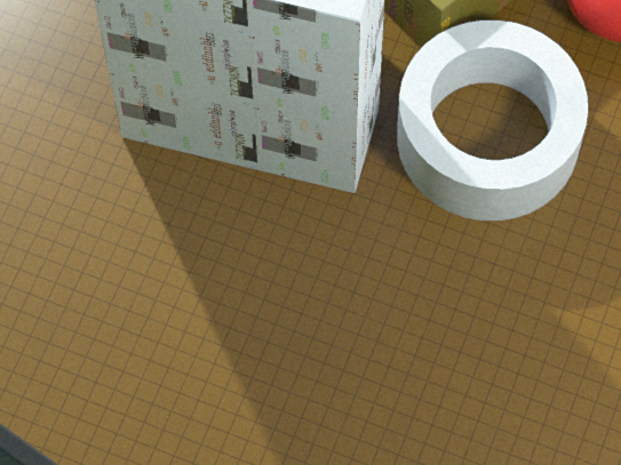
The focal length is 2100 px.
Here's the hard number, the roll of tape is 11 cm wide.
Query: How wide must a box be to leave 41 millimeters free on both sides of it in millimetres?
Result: 192 millimeters
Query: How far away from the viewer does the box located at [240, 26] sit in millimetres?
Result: Roughly 1120 millimeters
